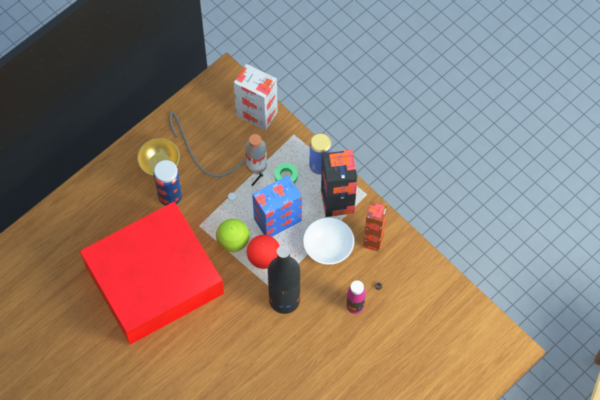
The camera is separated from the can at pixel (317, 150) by 366 centimetres.
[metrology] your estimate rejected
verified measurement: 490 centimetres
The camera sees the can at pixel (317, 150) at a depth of 490 centimetres.
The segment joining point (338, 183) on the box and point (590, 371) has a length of 160 centimetres.
